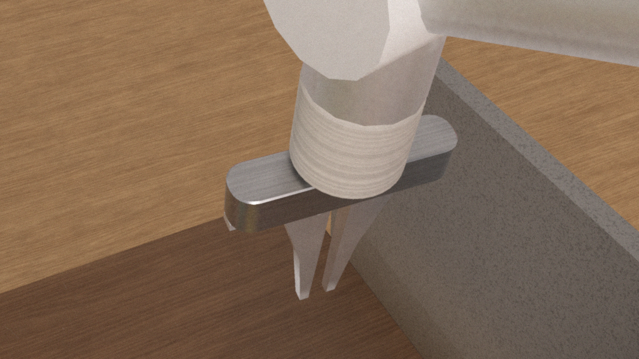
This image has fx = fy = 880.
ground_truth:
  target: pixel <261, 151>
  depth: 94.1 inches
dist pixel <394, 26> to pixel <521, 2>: 1.9 inches
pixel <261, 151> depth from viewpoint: 94.1 inches
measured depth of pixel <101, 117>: 98 inches
